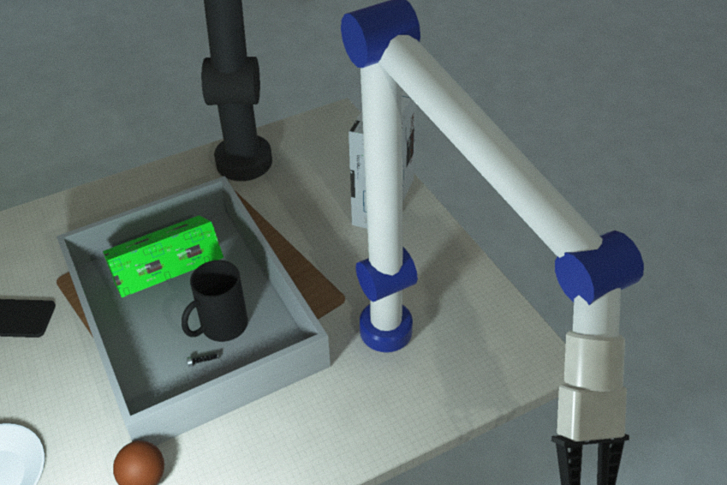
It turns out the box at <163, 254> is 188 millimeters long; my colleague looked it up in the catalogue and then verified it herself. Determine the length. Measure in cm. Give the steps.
True span = 18.8 cm (from the question)
There's nothing to calculate: the length is 18.8 cm.
